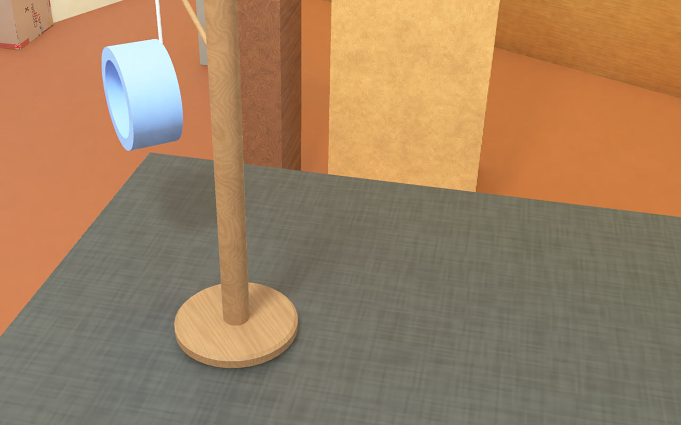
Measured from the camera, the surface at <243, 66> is 191.3 centimetres away.
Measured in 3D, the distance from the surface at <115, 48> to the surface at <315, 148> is 174 centimetres.
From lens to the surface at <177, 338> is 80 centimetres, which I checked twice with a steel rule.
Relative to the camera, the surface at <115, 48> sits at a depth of 81.5 centimetres.
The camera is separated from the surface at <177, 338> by 80 centimetres.
